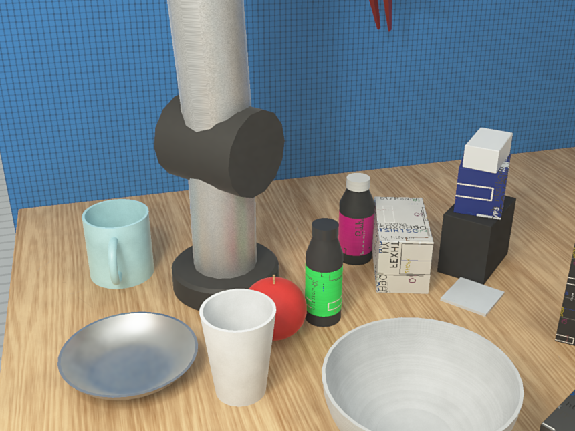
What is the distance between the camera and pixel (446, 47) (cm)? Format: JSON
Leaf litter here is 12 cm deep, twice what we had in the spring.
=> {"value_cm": 118}
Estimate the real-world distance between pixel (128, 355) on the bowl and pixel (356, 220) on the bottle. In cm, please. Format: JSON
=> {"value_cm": 33}
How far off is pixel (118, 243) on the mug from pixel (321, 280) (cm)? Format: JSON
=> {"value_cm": 26}
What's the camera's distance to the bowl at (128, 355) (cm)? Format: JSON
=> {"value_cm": 79}
